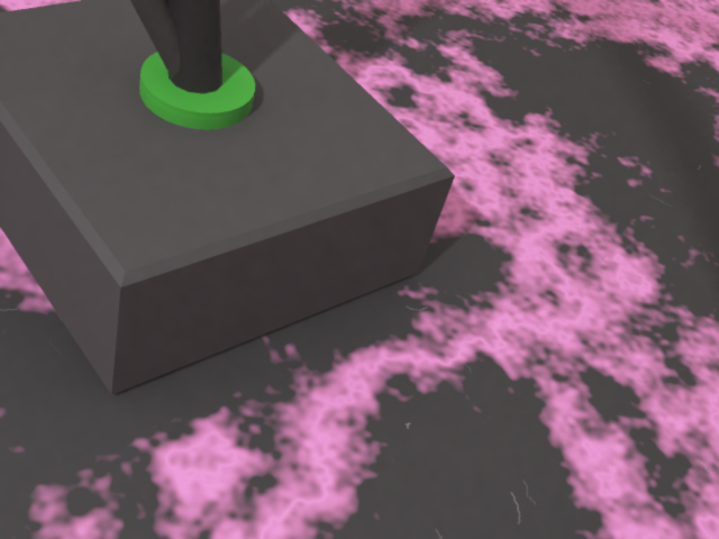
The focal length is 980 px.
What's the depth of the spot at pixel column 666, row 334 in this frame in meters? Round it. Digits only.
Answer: 0.29
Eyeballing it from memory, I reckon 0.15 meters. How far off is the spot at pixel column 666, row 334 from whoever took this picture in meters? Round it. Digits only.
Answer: 0.29
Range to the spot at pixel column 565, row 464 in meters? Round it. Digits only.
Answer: 0.24
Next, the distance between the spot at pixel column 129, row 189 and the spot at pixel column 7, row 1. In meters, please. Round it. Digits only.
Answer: 0.15
